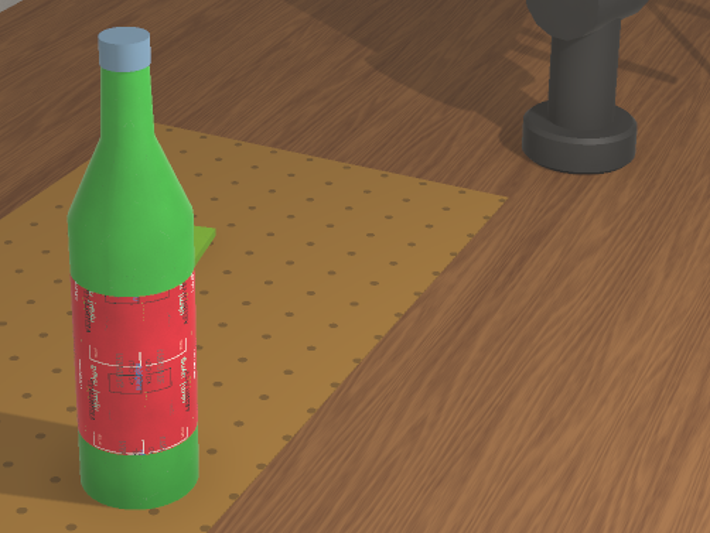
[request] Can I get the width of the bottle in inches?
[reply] 3 inches.
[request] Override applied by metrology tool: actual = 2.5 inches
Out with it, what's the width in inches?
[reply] 2.5 inches.
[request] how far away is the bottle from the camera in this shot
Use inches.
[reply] 34.2 inches.
